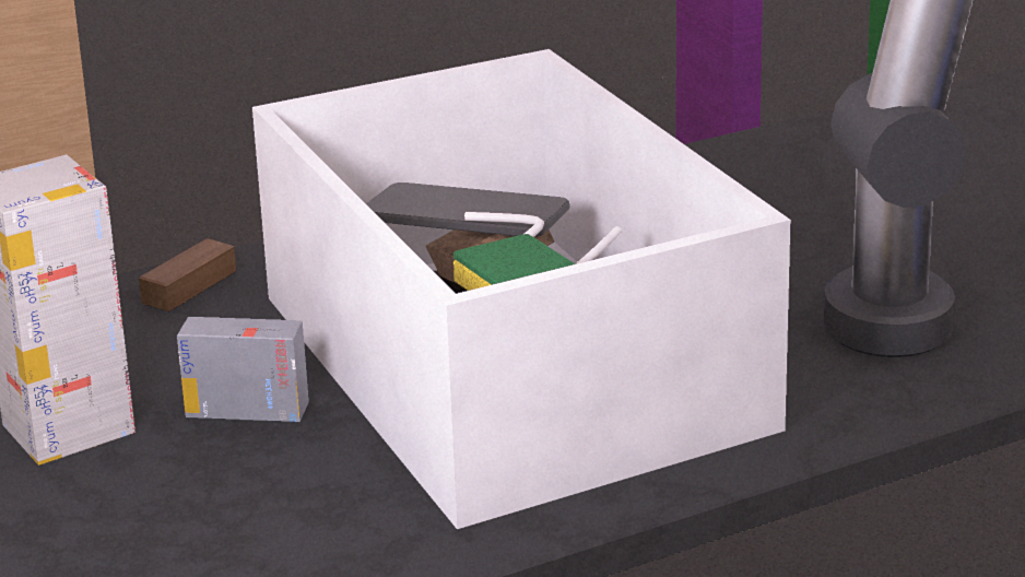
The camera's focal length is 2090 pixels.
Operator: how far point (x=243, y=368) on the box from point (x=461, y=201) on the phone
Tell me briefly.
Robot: approx 0.2 m
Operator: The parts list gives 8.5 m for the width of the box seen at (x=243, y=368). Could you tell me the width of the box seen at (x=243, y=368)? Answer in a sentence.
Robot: About 0.1 m, going by the photo. Is 8.5 m a typo?
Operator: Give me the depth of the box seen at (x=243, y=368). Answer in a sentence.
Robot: The depth is 1.5 m.
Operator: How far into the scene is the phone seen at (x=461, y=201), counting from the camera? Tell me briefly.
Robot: Depth: 1.7 m.
